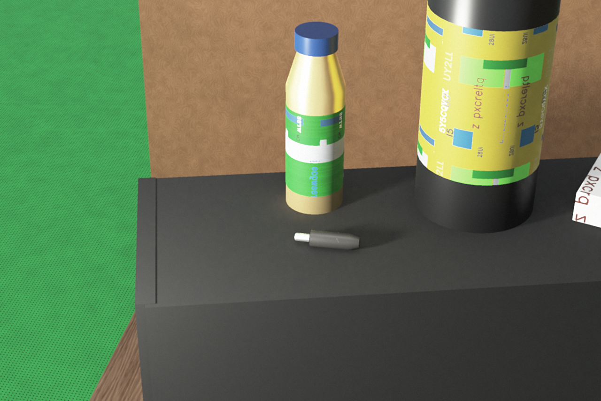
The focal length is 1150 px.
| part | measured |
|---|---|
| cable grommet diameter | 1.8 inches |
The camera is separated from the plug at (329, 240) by 31 inches.
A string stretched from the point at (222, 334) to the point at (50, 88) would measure 134 inches.
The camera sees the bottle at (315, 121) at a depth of 31 inches.
